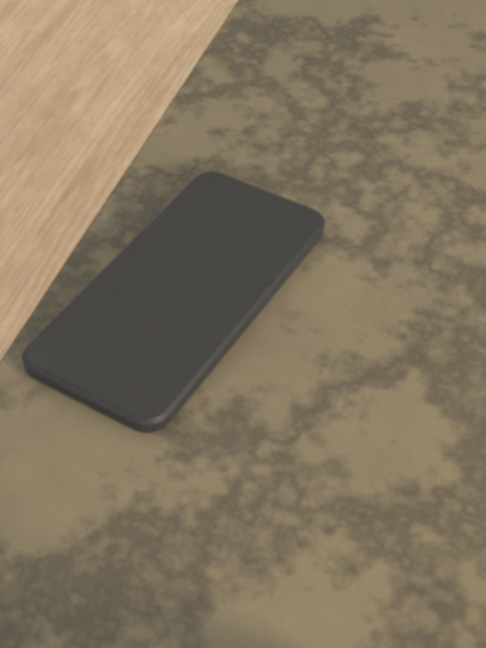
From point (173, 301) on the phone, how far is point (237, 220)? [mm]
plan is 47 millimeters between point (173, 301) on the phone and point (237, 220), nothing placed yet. 57 millimeters or so.
